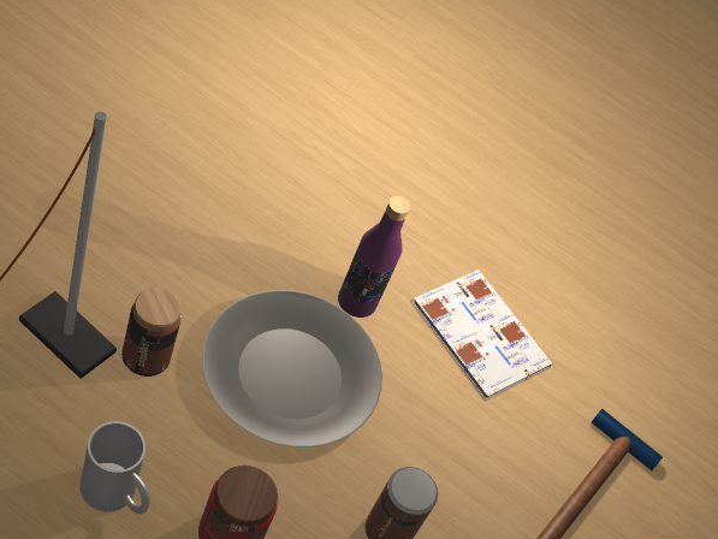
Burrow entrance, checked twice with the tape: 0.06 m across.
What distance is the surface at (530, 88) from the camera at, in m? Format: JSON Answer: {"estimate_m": 2.37}
